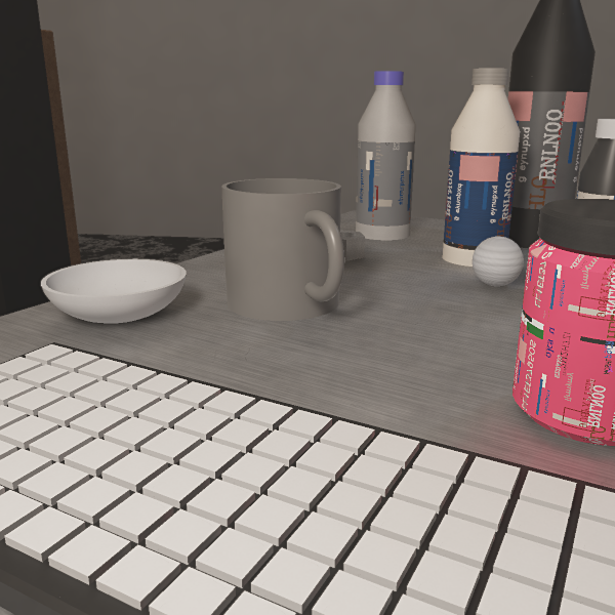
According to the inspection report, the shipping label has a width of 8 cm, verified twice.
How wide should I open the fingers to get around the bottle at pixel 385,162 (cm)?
5.7 cm
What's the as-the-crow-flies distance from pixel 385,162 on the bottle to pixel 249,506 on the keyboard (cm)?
48.3 cm
